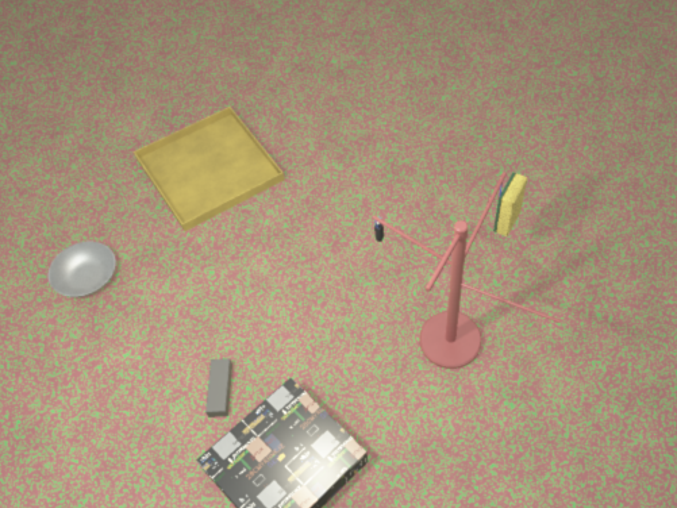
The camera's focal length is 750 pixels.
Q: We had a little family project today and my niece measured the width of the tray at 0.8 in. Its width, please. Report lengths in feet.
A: Roughly 0.8 ft. The 0.8 in figure must have the wrong number or unit.
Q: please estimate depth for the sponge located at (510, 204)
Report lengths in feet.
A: about 4.1 ft
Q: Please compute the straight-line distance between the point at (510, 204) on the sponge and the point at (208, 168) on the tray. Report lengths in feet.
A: about 2.2 ft
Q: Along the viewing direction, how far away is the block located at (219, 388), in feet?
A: about 4.1 ft
